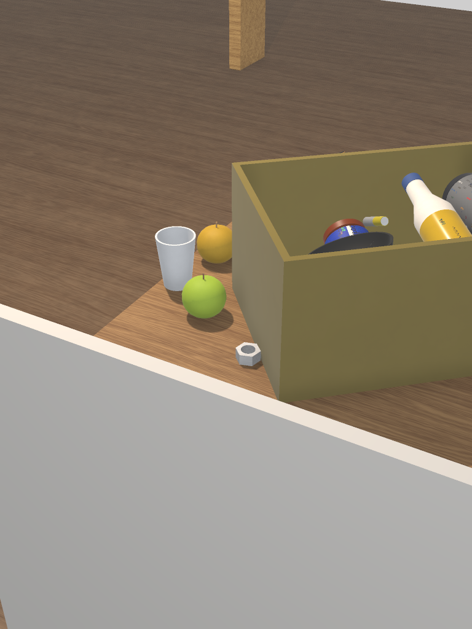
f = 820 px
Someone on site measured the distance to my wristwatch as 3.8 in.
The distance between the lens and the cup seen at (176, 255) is 51 in.
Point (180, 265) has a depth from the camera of 51.6 in.
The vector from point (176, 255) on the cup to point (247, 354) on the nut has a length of 8.9 in.
